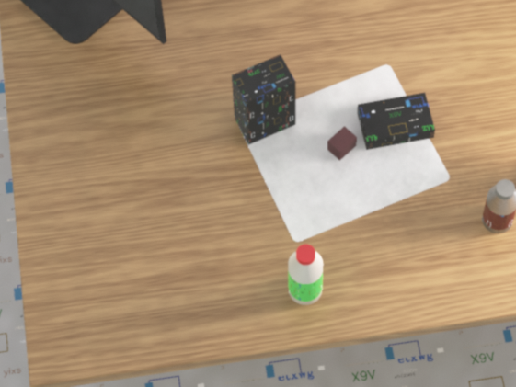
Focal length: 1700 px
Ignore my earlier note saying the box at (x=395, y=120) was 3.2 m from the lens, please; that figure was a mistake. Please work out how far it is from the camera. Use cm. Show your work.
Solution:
Actual size ≈ 11.9 cm
Edges: (360, 127), (430, 114)
Apparent size = √((430 - 360)² + (127 - 114)²) = 71 px
Depth = focal length × actual size / apparent size = 1700 × 11.9 / 71 = 284.9 cm
